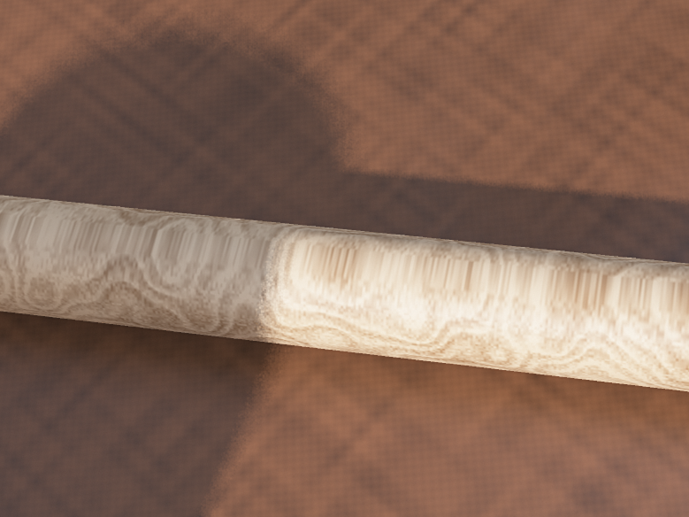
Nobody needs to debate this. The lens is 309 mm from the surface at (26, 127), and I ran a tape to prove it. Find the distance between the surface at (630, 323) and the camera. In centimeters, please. 24.2 centimeters
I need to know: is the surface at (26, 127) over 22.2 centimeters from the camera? Yep
